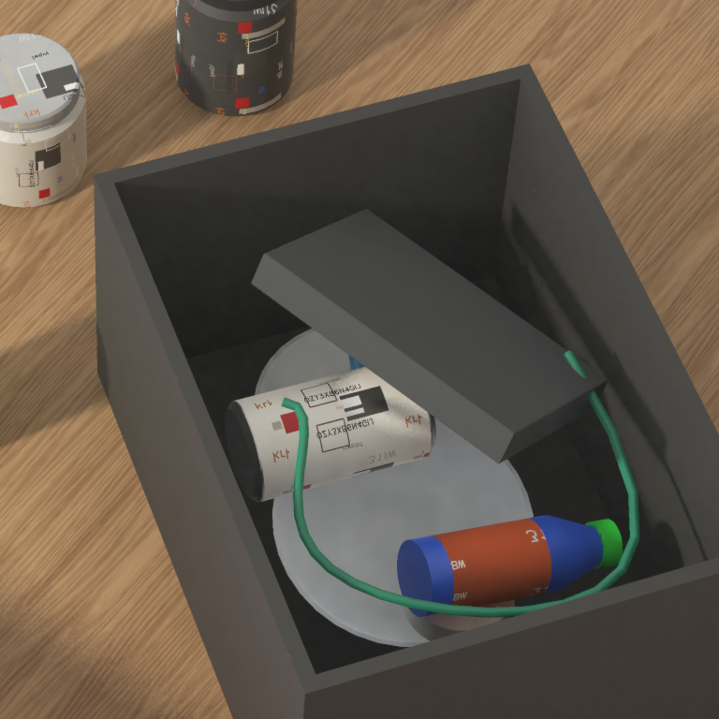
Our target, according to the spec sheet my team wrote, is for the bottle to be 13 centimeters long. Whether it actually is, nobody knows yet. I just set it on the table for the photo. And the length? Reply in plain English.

The overall length of the bottle works out to 14 centimeters.

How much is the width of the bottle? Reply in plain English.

In reality, the bottle is 5 centimeters wide.

